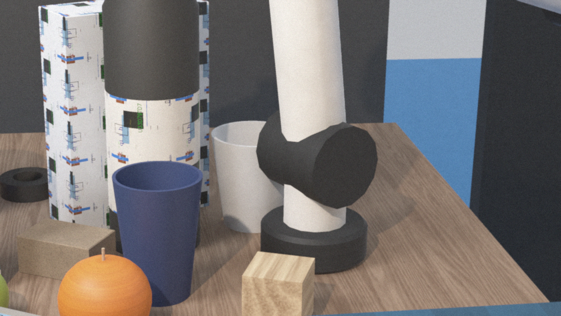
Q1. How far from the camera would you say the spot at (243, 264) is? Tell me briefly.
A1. It's about 100.3 cm away.

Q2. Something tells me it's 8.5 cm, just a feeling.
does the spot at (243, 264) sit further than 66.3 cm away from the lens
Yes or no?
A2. yes

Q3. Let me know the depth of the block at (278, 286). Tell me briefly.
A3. Around 85.9 cm.

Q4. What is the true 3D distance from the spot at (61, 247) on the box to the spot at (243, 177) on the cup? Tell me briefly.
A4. Straight line: 19.5 cm.

